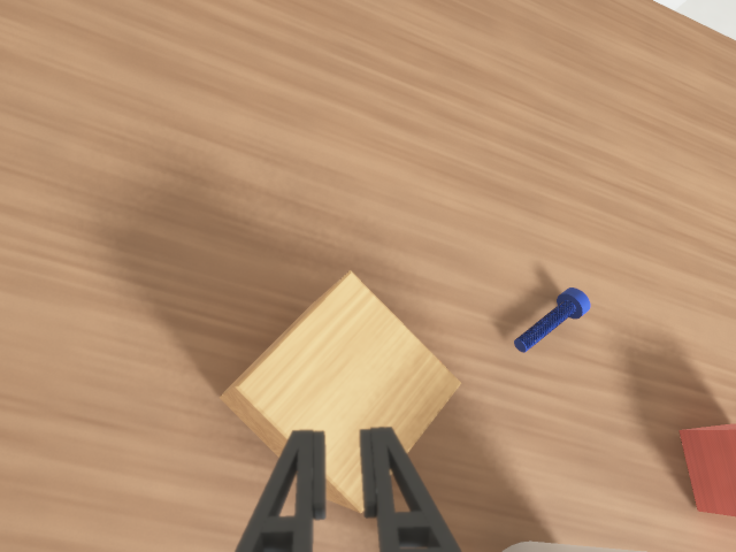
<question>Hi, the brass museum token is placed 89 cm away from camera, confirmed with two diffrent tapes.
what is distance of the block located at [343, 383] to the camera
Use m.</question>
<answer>0.185 m</answer>
